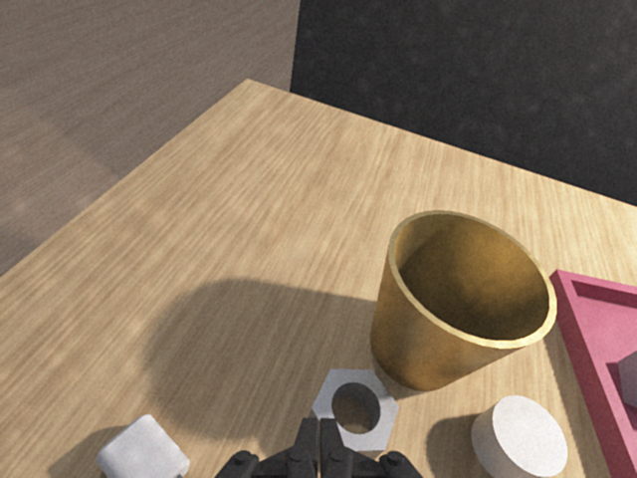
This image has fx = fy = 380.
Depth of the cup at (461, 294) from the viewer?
about 9.2 in

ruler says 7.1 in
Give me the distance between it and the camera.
7.1 in

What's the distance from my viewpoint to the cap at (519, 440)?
about 5.6 in

